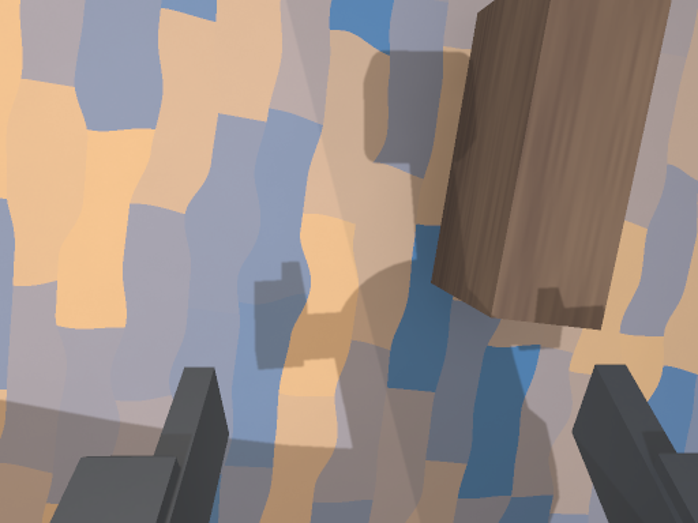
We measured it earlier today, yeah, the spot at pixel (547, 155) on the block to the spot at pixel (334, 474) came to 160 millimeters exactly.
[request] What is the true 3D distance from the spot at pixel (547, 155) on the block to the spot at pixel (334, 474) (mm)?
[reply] Between the spot at pixel (547, 155) on the block and the spot at pixel (334, 474), the distance is 160 mm.
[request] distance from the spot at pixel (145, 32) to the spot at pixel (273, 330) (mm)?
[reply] The straight-line distance between the spot at pixel (145, 32) and the spot at pixel (273, 330) is 124 mm.
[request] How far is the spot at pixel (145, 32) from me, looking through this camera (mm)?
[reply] The distance between the lens and the spot at pixel (145, 32) is 197 mm.
